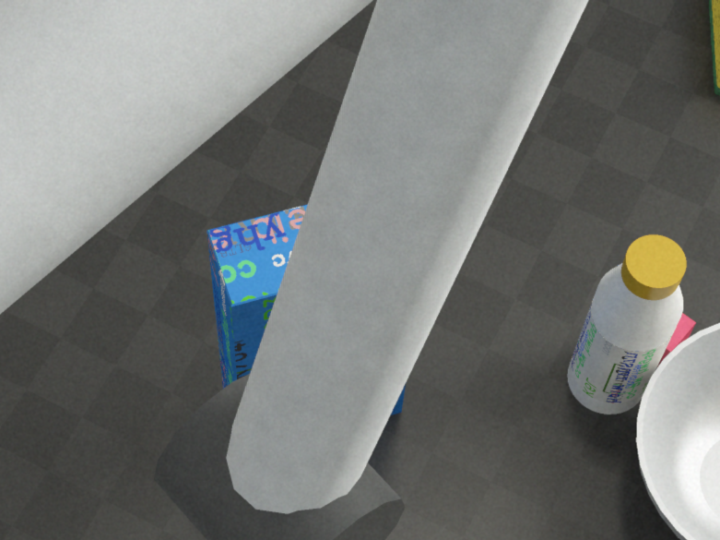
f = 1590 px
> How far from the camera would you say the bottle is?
Its depth is about 811 millimetres.
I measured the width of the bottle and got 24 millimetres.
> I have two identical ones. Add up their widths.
That would be 48 millimetres.
